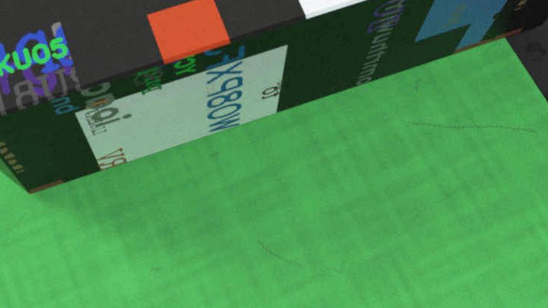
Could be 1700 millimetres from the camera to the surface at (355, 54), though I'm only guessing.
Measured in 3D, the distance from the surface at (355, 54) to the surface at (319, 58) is 13 millimetres.
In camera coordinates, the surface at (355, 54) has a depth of 217 millimetres.
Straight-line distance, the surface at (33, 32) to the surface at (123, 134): 41 millimetres.
